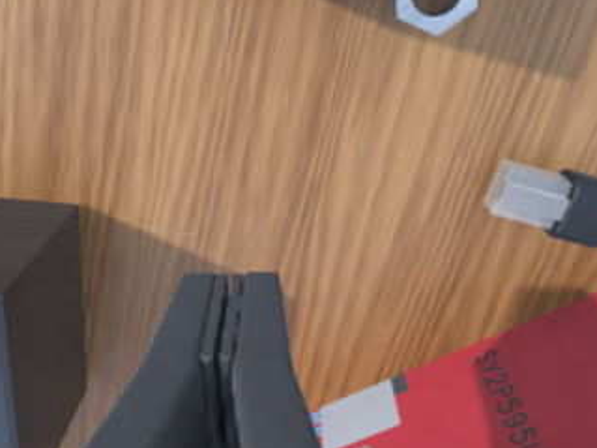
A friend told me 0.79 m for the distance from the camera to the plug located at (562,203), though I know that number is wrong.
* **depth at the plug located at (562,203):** 0.138 m
